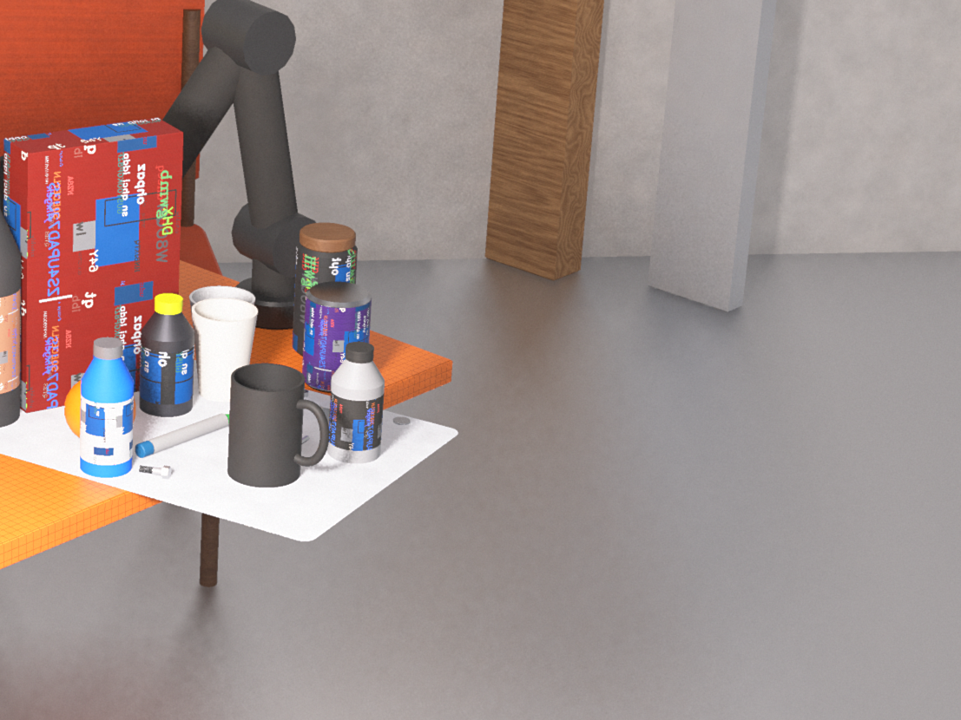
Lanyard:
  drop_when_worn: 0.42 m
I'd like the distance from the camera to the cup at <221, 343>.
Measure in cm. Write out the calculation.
Real size ≈ 6.1 cm
Endpoints: (195, 350), (251, 350)
Size in the image = 251 − 195 = 56 px
Focal length ≈ 2800 px
Depth = focal length × real size ÷ size in the image = 2800 × 6.1 ÷ 56 = 305.0 cm
